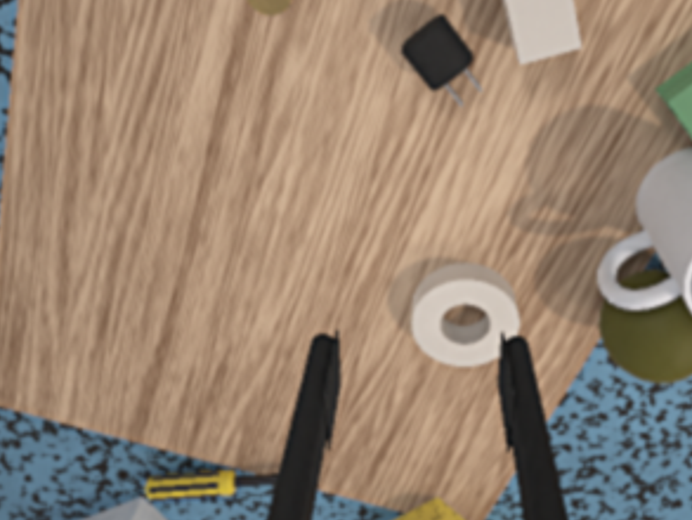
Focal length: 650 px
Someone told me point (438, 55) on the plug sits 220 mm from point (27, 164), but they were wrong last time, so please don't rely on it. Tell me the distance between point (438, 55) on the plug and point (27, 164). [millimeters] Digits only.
253

